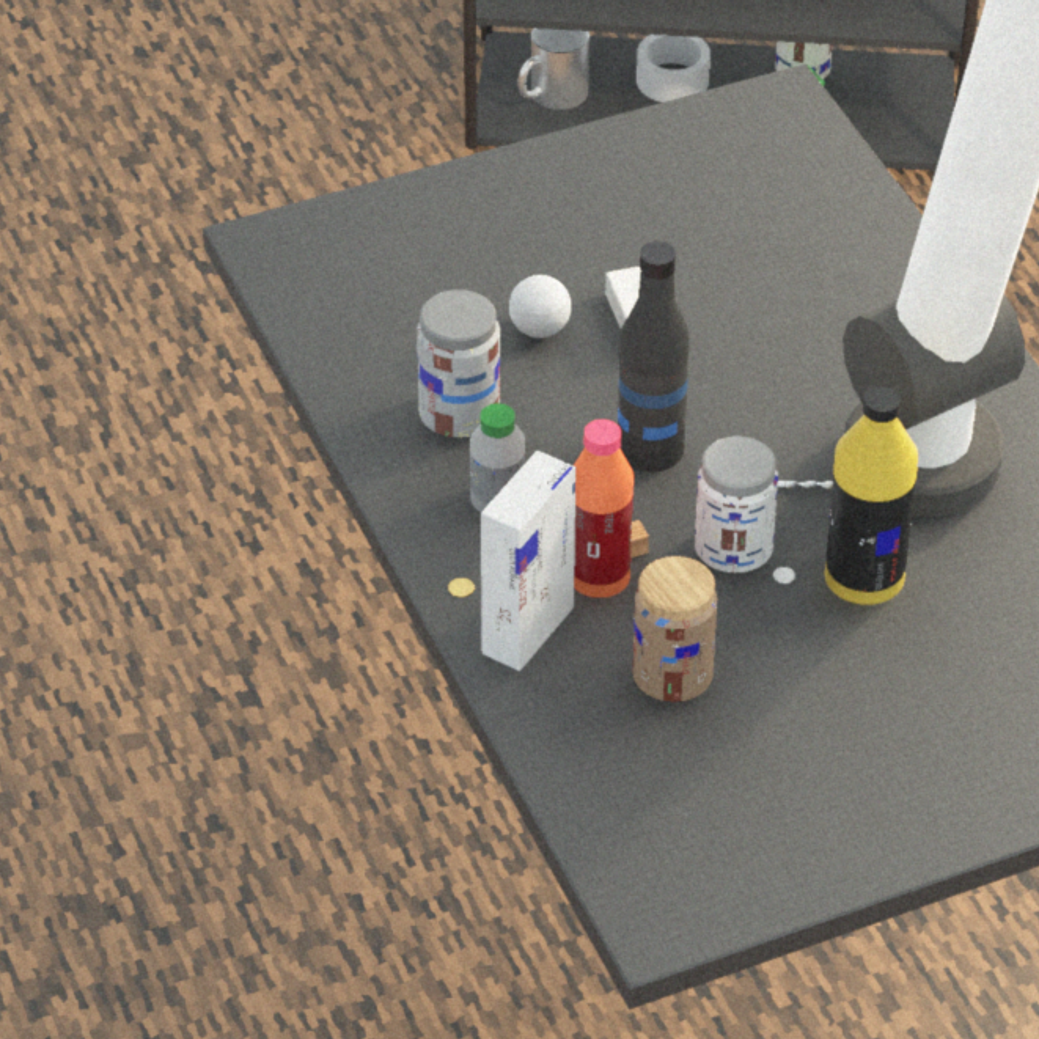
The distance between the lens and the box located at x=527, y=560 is 2.94 meters.
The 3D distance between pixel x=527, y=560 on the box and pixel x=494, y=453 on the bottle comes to 0.19 meters.
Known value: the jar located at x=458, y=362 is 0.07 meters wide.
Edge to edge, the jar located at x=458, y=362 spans 0.07 meters.
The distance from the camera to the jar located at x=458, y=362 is 3.13 meters.
